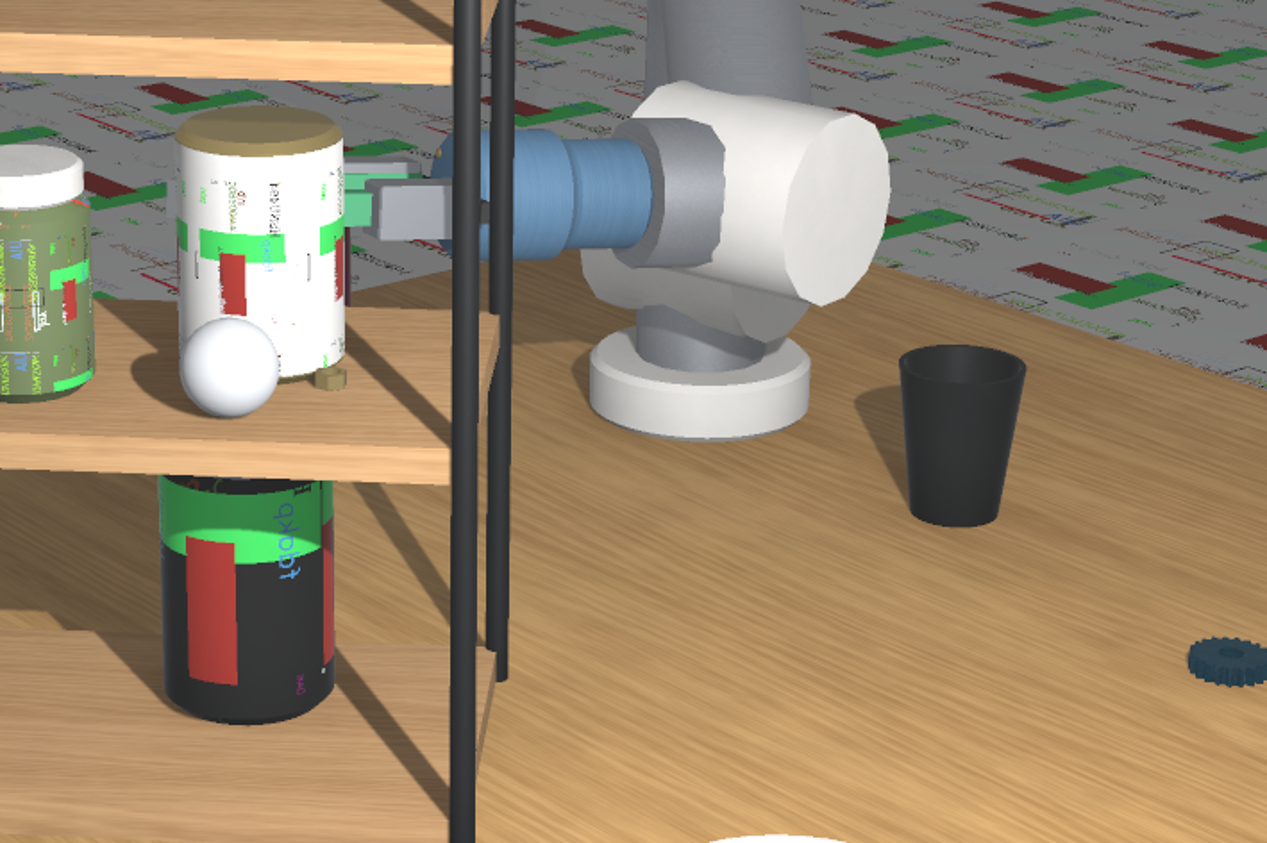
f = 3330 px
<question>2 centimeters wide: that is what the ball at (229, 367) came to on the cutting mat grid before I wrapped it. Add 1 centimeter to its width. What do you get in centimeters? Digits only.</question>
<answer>3</answer>
